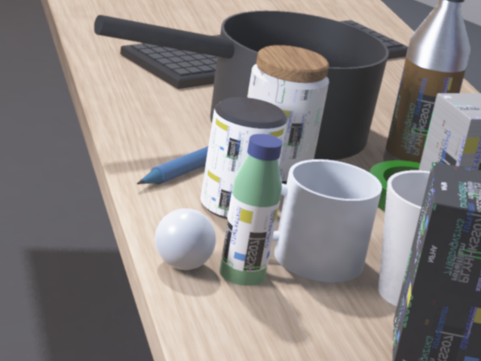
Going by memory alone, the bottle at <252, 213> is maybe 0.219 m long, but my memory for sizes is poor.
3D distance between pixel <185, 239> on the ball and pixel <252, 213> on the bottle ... 0.065 m
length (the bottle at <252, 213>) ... 0.142 m
